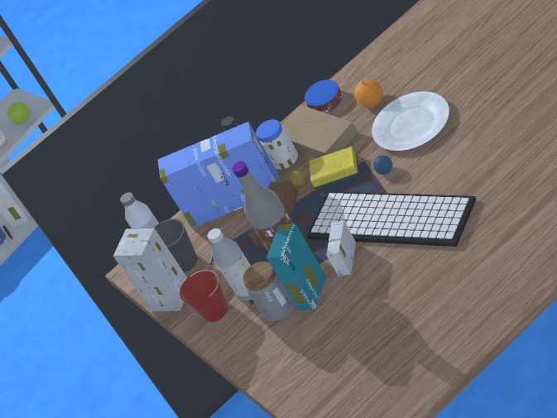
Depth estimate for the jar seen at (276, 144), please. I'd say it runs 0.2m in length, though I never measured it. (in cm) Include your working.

Real size: about 11.5 cm
Edge pixels: (264, 121), (289, 165)
Size in the image = sqrt((289 - 264)^2 + (165 - 121)^2) = 51 px
Focal length: about 1720 px
Depth = focal length * real size / size in the image = 1720 * 11.5 / 51 = 387.8 cm
